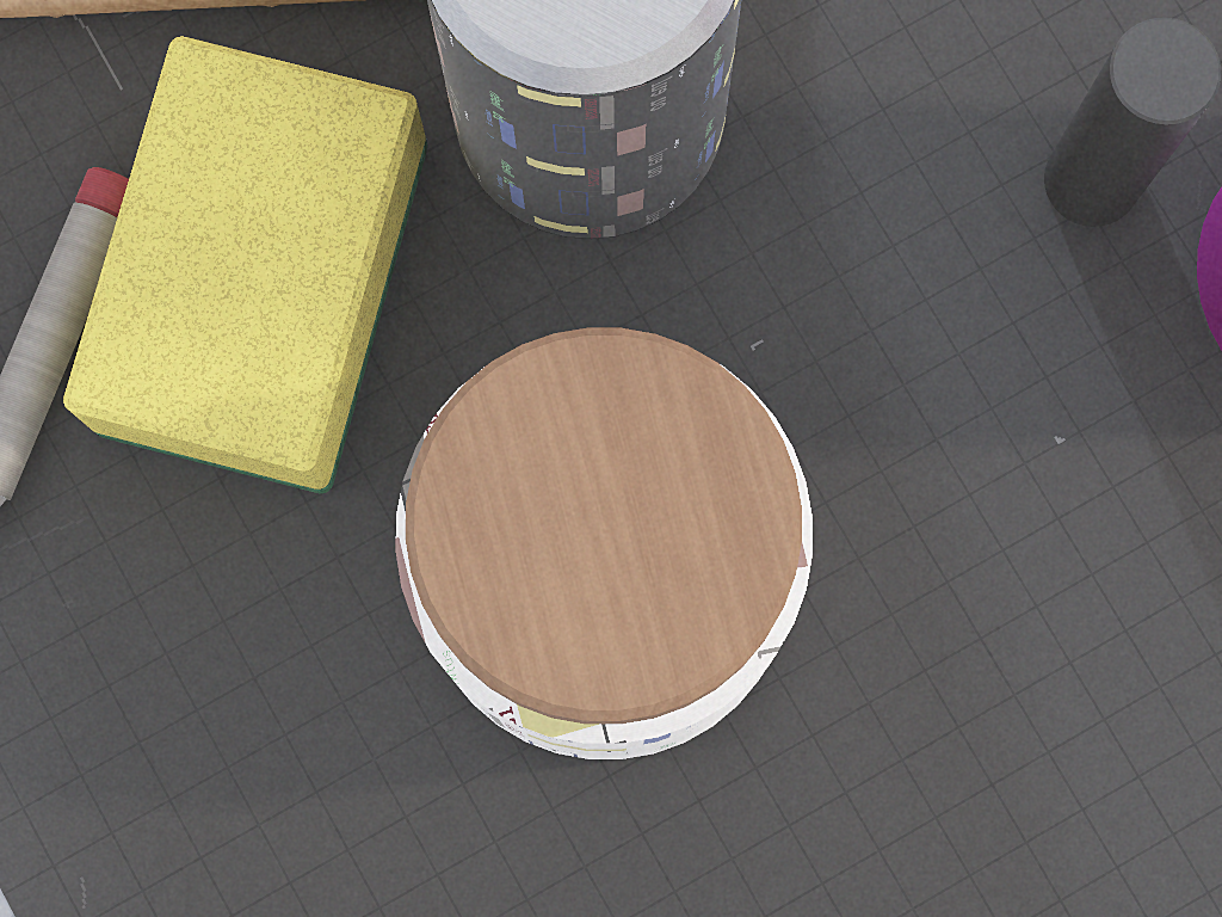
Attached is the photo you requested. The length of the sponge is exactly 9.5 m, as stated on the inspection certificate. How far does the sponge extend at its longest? Roughly 9.5 cm. The 9.5 m figure must have the wrong number or unit.
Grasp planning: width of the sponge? Roughly 6.5 cm.
